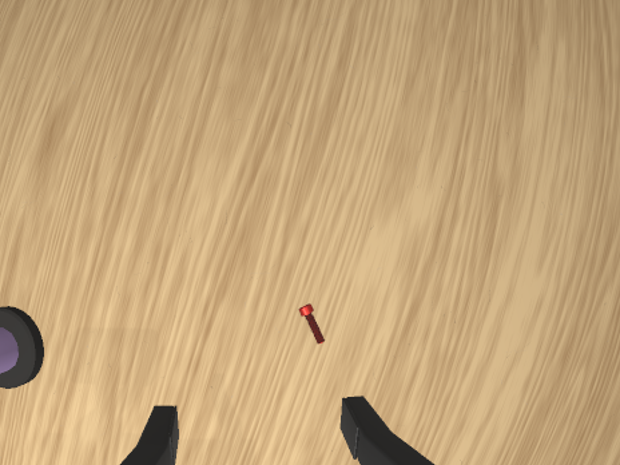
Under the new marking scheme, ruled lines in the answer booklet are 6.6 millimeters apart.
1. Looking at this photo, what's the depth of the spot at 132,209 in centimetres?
The depth of the spot at 132,209 is 44.4 cm.
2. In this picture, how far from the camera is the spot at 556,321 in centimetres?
The spot at 556,321 is at a depth of 43 cm.
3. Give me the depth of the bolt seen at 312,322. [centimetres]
Seen from the camera, the bolt seen at 312,322 lies at a depth of 42.7 cm.
